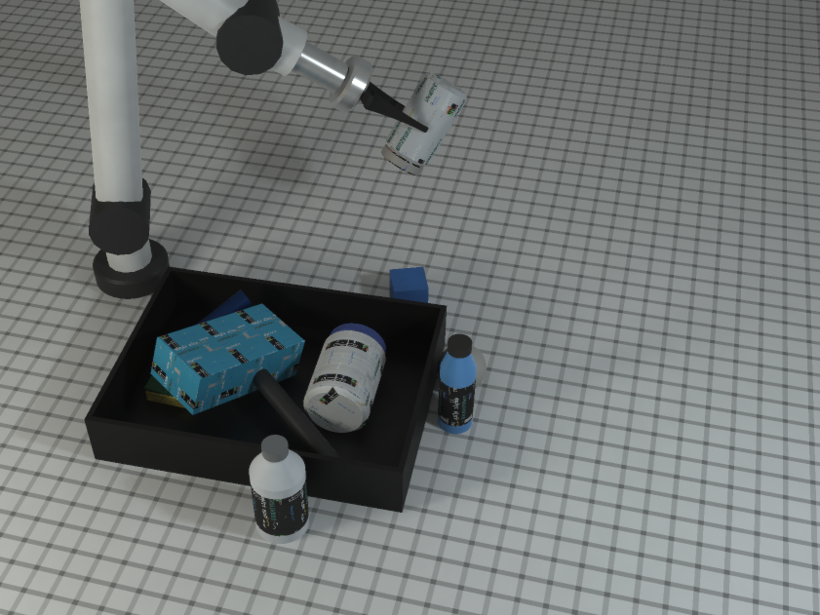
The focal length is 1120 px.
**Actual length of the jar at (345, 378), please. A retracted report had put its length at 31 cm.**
The longest visible dimension of the jar at (345, 378) is 15 cm.

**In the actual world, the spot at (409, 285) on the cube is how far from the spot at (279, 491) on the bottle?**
The segment joining the spot at (409, 285) on the cube and the spot at (279, 491) on the bottle has a length of 44 cm.

